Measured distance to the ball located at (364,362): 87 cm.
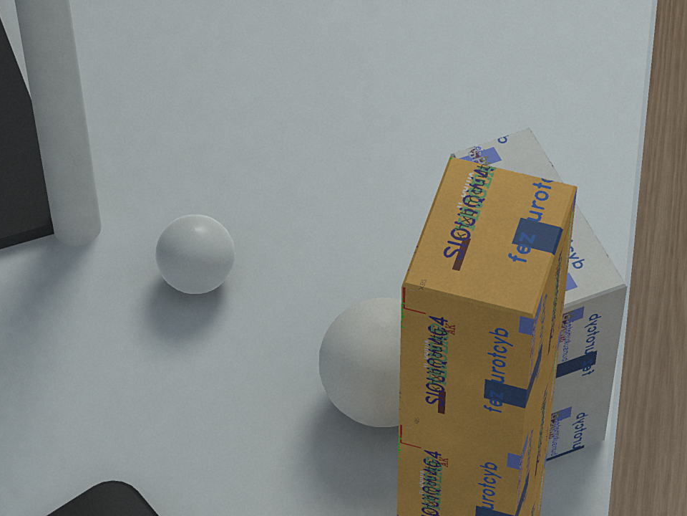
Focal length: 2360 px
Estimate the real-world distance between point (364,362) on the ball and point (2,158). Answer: It comes to 20.1 cm.
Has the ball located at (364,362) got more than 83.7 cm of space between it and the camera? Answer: Yes.
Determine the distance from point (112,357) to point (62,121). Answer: I get 9.6 cm.
